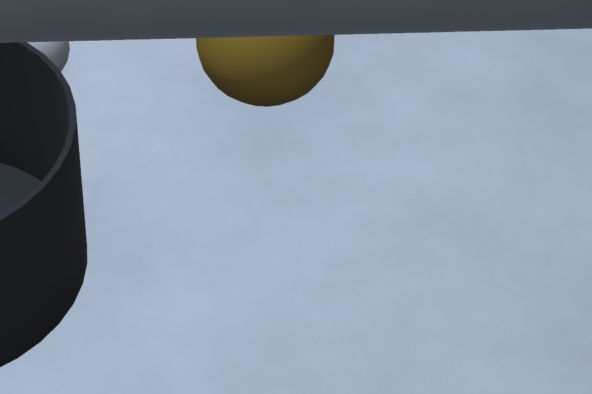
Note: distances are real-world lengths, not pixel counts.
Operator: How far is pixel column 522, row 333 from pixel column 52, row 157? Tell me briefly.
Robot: Roughly 261 mm in a straight line.
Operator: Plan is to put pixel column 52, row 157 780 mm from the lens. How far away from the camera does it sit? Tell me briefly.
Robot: Roughly 757 mm.
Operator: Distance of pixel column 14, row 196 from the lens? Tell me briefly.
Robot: 772 mm from the camera.
